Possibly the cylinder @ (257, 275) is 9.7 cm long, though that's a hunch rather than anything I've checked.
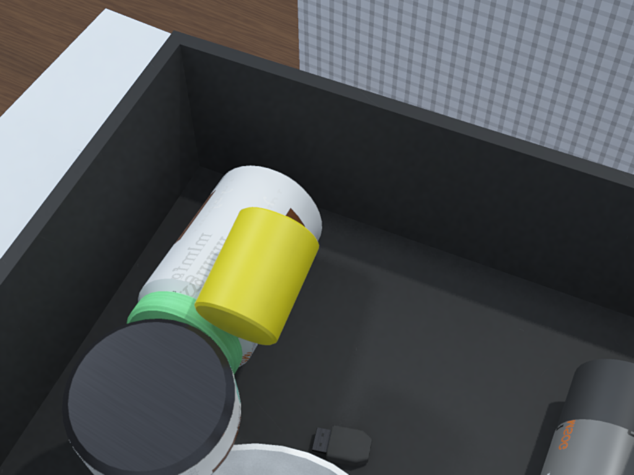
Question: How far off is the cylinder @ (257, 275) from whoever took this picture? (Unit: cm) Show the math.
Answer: Physical size ≈ 7.0 cm
Opposite edges: (230, 333), (284, 215)
Apparent size = √((284 - 230)² + (333 - 215)²) = 130 px
Focal length ≈ 1000 px
Distance from the camera = focal length · physical size / apparent size = 1000 · 7.0 / 130 = 53.8 cm
